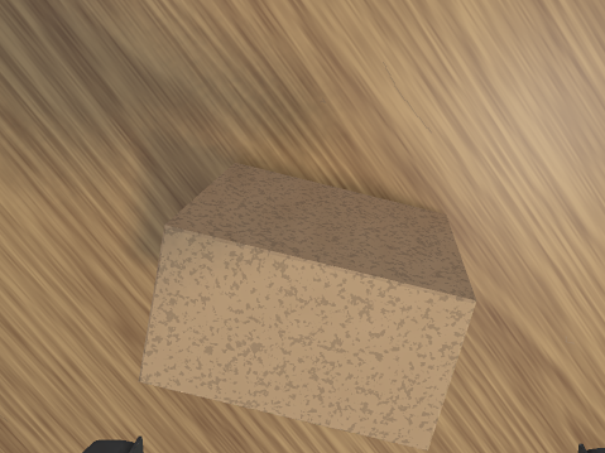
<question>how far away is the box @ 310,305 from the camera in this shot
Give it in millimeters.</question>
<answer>189mm</answer>
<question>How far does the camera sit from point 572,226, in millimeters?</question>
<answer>264mm</answer>
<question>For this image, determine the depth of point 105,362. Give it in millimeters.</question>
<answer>314mm</answer>
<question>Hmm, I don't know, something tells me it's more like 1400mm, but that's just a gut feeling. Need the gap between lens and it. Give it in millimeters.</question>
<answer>314mm</answer>
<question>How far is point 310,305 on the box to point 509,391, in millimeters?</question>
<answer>153mm</answer>
